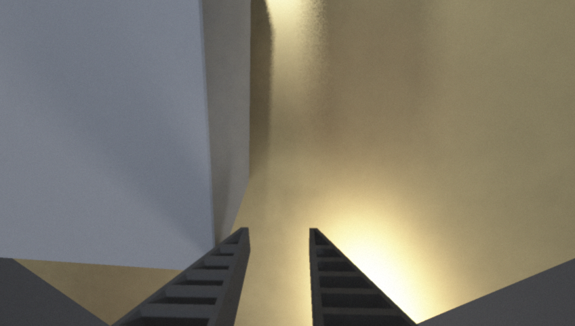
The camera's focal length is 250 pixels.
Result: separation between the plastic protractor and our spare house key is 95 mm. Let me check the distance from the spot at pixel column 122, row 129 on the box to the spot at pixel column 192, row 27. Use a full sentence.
Measured in 3D, the distance from the spot at pixel column 122, row 129 on the box to the spot at pixel column 192, row 27 is 46 mm.

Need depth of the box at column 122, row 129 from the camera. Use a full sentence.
Along the camera's viewing axis, the box at column 122, row 129 is 95 mm out.

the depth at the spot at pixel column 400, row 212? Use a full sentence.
Measured from the camera, the spot at pixel column 400, row 212 is 219 mm away.

